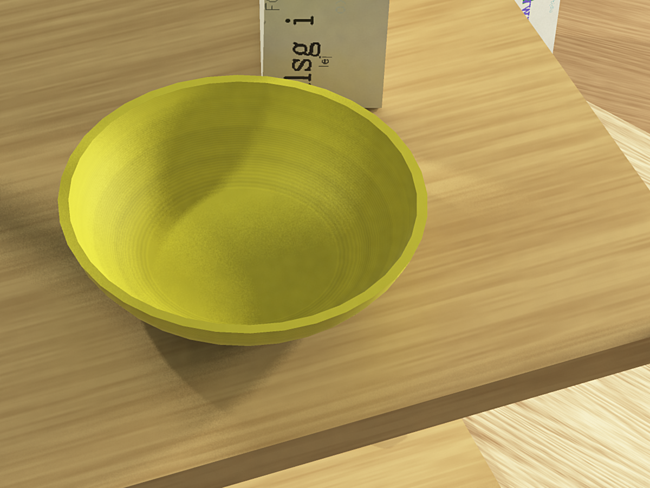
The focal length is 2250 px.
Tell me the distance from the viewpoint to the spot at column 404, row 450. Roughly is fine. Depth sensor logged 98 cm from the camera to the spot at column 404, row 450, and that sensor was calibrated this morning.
98 cm
